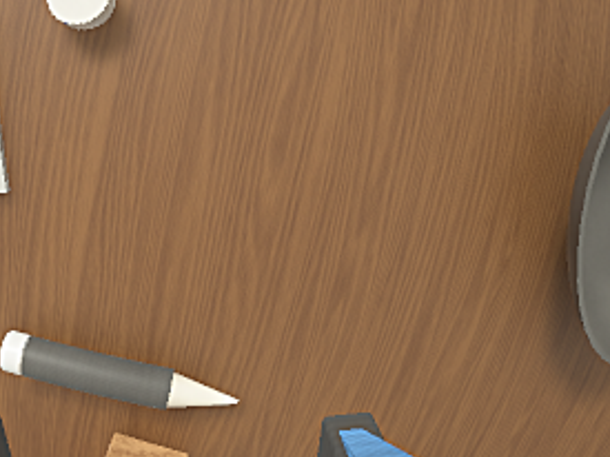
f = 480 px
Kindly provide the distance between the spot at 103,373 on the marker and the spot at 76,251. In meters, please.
About 0.052 metres apart.
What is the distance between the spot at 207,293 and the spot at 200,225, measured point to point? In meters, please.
0.03 metres or so.
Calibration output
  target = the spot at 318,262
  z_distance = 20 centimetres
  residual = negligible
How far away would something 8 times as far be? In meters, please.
Going by the figure you gave, it's 1.6 metres.
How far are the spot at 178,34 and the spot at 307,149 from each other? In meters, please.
0.067 metres
